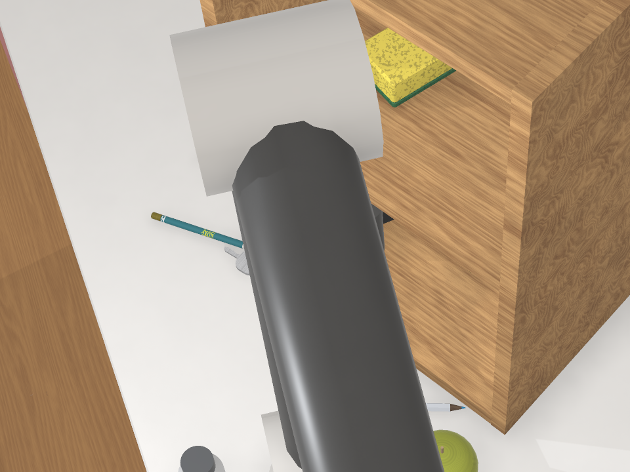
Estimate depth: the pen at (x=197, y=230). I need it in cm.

153.4 centimetres or so.

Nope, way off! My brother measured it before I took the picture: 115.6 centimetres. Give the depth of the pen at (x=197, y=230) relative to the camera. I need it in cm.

The camera is 115.6 centimetres from the pen at (x=197, y=230).

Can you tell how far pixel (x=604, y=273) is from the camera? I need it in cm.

The depth is 101.1 centimetres.

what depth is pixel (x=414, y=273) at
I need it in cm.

The camera is 111.1 centimetres from pixel (x=414, y=273).

